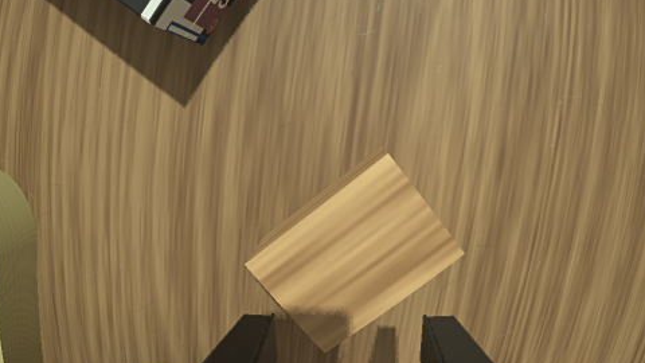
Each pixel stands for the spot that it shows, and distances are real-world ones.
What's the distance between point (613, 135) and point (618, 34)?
roughly 44mm

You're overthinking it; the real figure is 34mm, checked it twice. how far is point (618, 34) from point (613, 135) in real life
34mm

